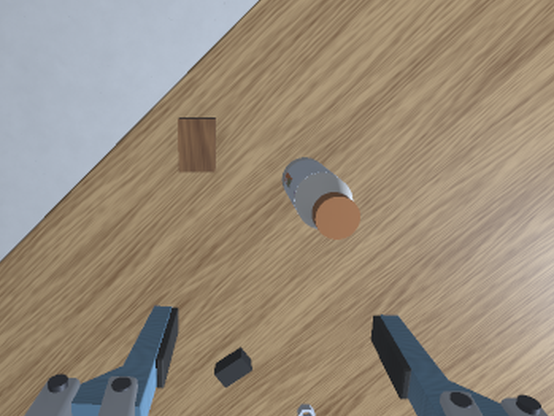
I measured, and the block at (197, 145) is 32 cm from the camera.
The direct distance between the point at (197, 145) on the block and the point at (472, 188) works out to 23 cm.
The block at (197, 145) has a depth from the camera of 32 cm.
